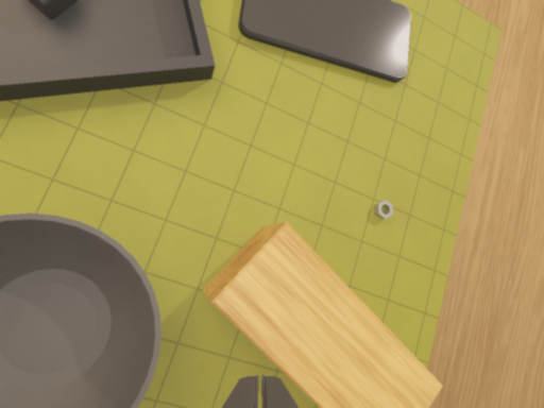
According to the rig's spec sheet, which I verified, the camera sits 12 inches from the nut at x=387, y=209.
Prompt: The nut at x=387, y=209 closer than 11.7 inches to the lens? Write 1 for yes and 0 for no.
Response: 0

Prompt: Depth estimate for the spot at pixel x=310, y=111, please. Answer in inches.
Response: 11.7 inches

